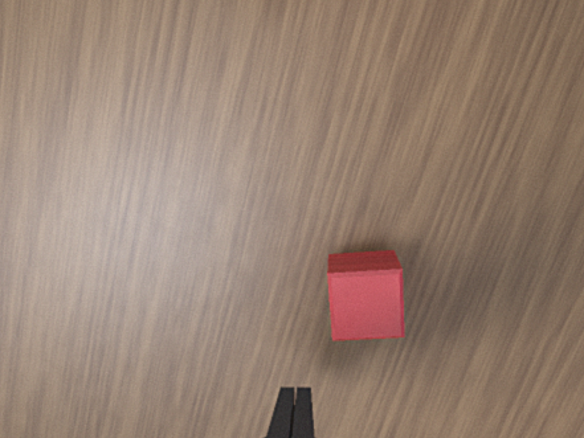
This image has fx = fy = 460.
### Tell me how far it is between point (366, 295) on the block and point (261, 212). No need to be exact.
2 inches

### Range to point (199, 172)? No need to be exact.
7 inches

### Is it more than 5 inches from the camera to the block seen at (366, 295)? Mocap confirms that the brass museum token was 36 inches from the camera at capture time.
Yes

